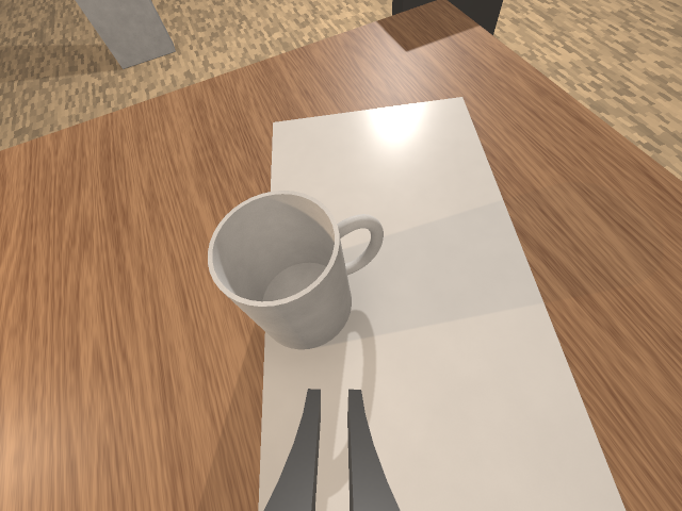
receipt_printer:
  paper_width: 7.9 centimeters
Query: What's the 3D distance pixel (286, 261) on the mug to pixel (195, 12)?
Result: About 259.4 centimeters.
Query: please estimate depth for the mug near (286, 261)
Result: About 30.3 centimeters.
